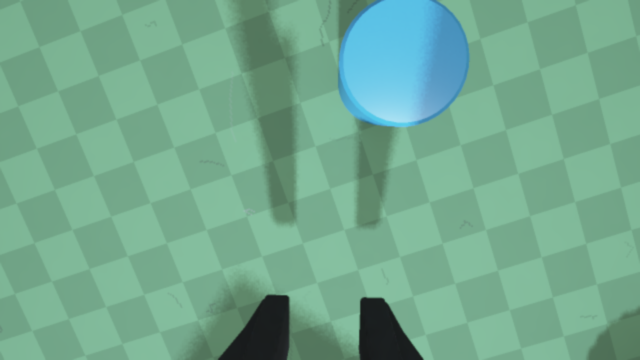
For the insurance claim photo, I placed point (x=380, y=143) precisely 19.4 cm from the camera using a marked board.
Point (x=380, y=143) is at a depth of 19.4 cm.
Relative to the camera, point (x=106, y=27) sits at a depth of 19.1 cm.
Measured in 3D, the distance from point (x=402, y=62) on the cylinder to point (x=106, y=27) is 14.9 cm.
